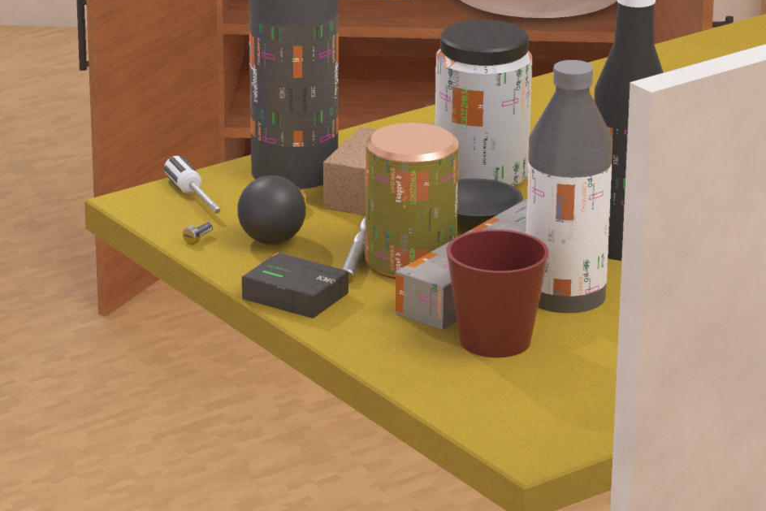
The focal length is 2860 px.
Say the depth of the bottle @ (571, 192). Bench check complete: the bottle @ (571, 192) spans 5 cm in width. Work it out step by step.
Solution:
True size = 5.0 cm (from the question)
Endpoints: (527, 185), (610, 188)
Size in pixels = √((610 − 527)² + (188 − 185)²) = 83 px
Distance from the camera = focal length × true size ÷ size in pixels = 2860 × 5.0 ÷ 83 = 172.3 cm
